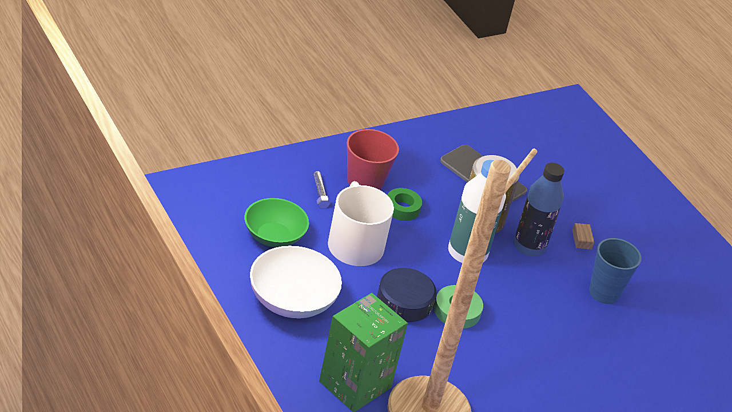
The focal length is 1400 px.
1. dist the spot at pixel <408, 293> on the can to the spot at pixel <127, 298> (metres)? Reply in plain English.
0.47m or so.
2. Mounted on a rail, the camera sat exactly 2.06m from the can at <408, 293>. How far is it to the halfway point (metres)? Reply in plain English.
Going by the figure you gave, it's 1.03m.
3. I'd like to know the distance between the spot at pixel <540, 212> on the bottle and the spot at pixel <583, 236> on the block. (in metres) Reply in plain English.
Straight line: 0.12m.
